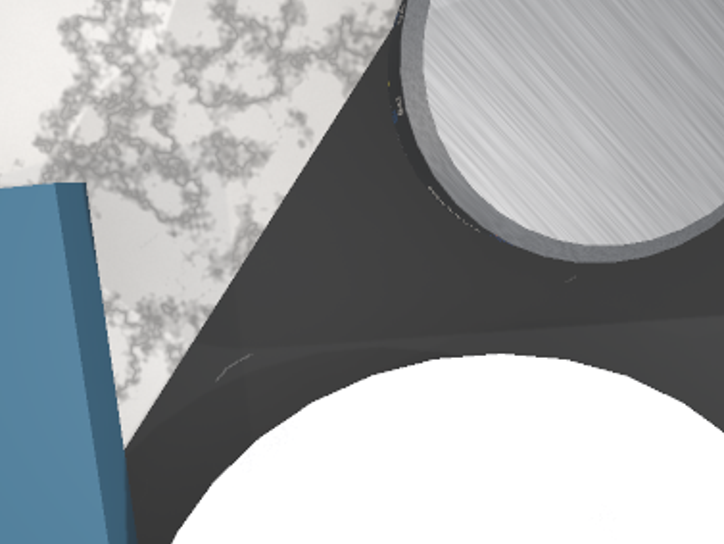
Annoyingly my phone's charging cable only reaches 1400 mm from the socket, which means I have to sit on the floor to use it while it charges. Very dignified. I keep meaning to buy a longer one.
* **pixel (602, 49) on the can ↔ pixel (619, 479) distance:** 105 mm
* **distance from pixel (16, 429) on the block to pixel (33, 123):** 73 mm
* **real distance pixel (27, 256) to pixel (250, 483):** 73 mm
